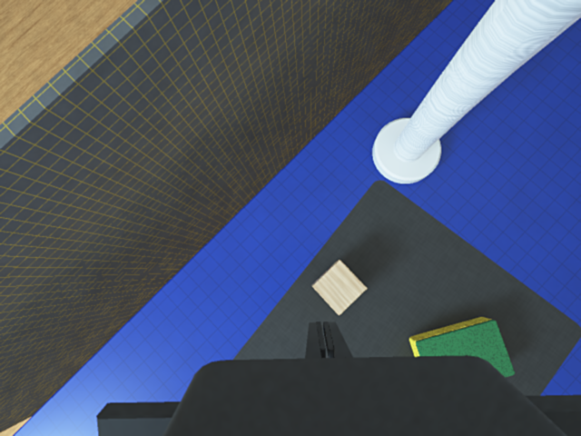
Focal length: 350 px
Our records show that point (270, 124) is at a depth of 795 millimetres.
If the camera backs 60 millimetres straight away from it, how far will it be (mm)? 855 millimetres
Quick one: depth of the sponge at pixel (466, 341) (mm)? 421 millimetres
